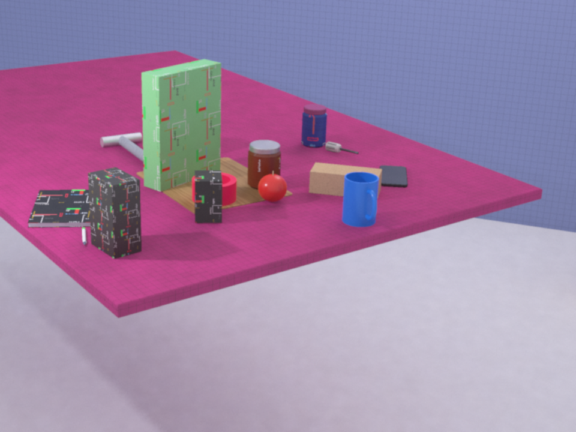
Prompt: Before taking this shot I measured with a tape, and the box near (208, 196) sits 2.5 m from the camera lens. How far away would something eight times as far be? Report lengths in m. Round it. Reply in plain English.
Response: That comes to 20 m.

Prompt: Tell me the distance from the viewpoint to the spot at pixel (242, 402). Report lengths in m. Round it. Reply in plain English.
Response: That's 3.7 m.

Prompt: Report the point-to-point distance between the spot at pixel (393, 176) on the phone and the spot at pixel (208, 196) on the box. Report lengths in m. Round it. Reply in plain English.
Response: It comes to 0.7 m.

